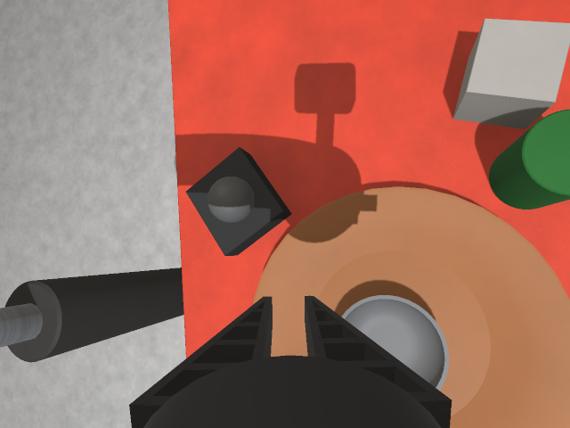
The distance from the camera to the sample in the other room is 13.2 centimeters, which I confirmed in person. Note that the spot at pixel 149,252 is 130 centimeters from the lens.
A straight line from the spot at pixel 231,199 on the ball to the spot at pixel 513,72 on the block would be 21.5 centimeters long.
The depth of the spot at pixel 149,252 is 130 centimeters.
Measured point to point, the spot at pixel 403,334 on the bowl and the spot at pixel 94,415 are 147.2 centimeters apart.
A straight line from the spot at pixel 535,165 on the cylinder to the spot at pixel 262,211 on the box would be 19.5 centimeters long.
